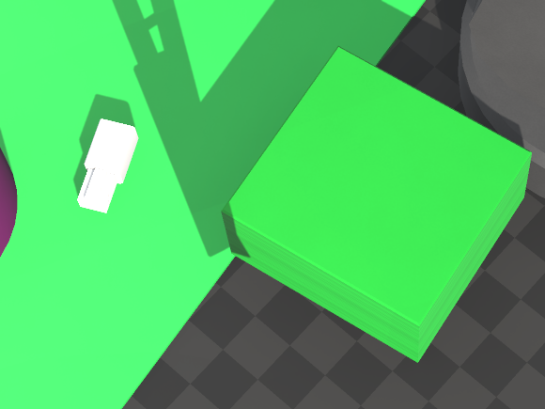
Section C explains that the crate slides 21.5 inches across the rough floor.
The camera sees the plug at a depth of 27.5 inches.
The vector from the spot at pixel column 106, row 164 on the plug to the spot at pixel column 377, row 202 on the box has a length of 4.8 inches.
